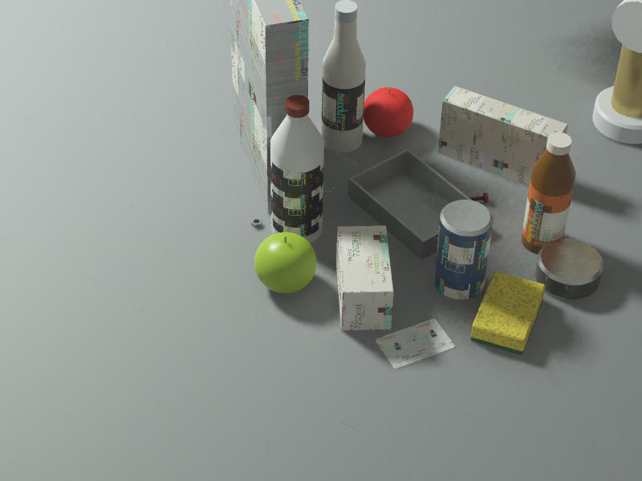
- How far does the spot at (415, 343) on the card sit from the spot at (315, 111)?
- about 48 cm
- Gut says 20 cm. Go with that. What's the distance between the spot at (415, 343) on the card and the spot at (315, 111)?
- about 48 cm
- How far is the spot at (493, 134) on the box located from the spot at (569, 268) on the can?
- about 24 cm
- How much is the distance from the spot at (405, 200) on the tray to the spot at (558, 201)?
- about 23 cm
